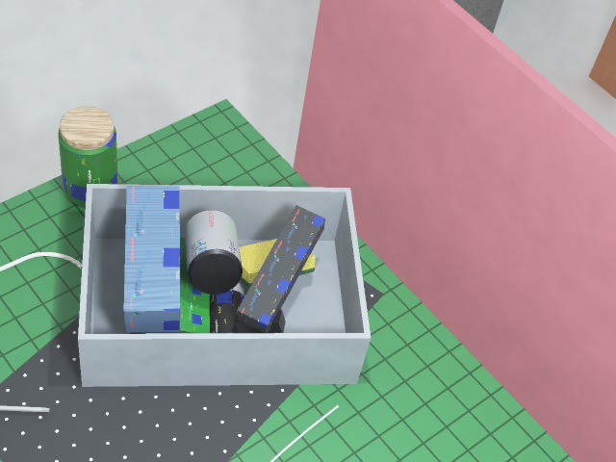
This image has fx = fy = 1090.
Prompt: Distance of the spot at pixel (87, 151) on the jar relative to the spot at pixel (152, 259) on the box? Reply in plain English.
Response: From the spot at pixel (152, 259) on the box to the spot at pixel (87, 151) on the jar it is 0.23m.

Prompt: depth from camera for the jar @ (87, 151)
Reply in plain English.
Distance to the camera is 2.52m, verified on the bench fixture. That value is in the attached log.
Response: The camera sees the jar @ (87, 151) at a depth of 2.52m.

